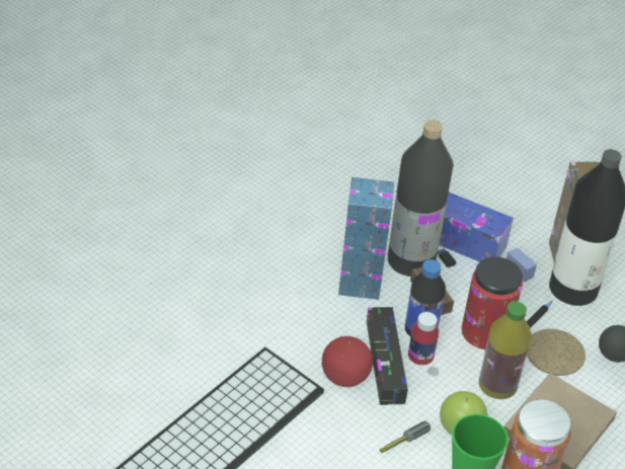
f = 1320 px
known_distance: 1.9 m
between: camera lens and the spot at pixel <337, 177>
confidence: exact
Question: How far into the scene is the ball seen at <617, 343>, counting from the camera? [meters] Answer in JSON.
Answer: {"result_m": 1.6}

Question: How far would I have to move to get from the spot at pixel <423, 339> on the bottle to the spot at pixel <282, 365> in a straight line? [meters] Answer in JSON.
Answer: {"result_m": 0.2}

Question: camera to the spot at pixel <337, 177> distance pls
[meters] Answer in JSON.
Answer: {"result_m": 1.9}

